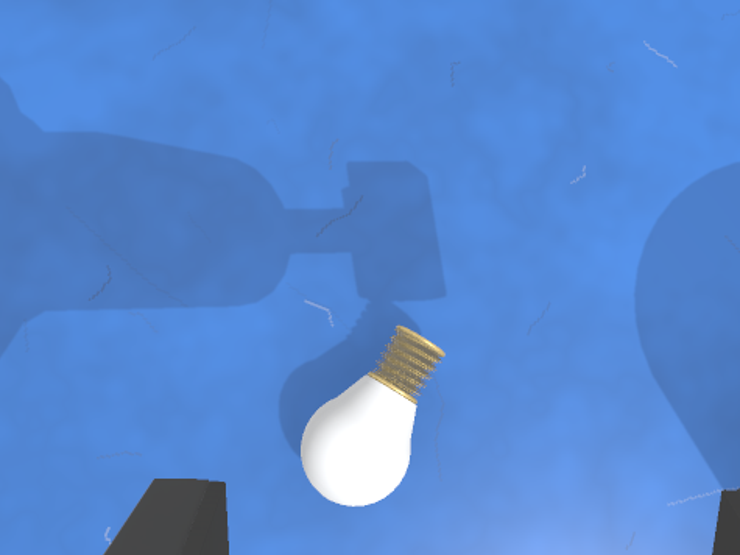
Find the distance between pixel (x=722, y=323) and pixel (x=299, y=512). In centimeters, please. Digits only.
12
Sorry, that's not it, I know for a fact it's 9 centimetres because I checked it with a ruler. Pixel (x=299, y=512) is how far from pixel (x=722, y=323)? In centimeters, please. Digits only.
9
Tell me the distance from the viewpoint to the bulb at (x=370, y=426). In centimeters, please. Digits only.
14
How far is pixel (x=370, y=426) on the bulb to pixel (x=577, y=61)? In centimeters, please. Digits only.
9
